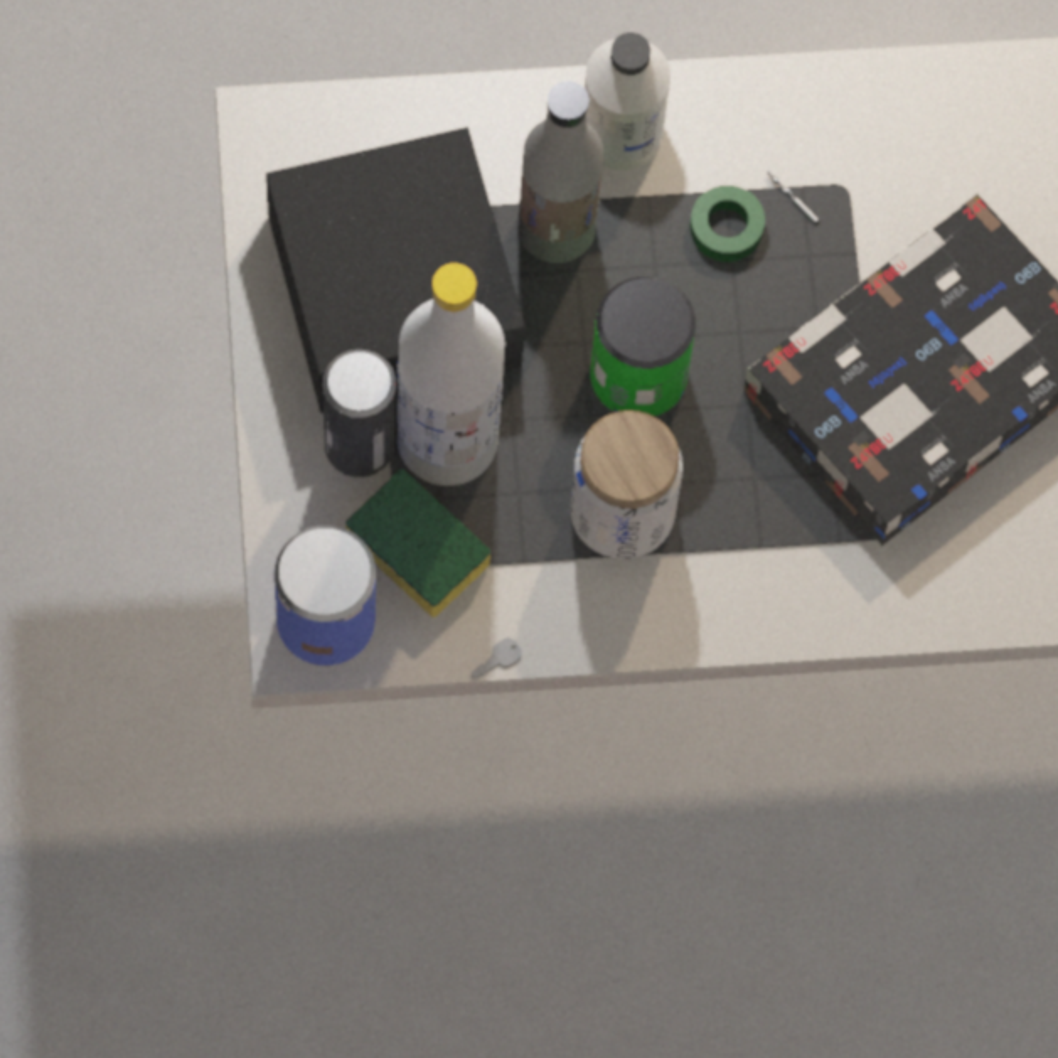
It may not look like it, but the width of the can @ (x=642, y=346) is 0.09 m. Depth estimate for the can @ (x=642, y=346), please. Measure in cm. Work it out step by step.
Real size = 9.0 cm (from the question)
Opposite edges: (593, 339), (690, 350)
Size in pixels = √((690 − 593)² + (350 − 339)²) = 98 px
Focal length ≈ 5080 px
Distance from the camera = focal length × real size / size in pixels = 5080 × 9.0 / 98 = 466.5 cm
